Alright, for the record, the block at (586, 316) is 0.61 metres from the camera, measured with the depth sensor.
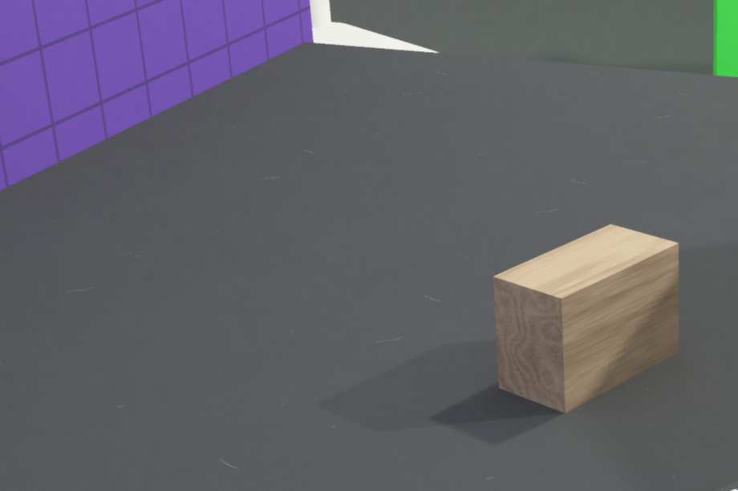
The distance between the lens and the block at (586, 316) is 0.61 metres.
